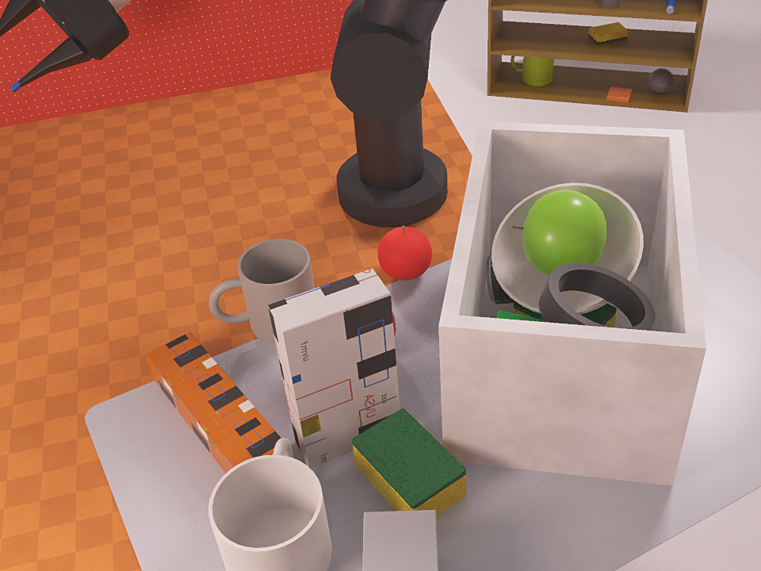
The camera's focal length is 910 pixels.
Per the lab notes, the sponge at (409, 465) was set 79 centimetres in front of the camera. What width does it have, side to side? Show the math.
Distance from the camera ≈ 79.0 cm, as given
Opposite edges: (380, 493), (437, 441)
Apparent size = √((437 - 380)² + (493 - 441)²) = 77 px
Real size = distance from the camera × apparent size / focal length = 79.0 × 77 / 910 = 6.7 cm
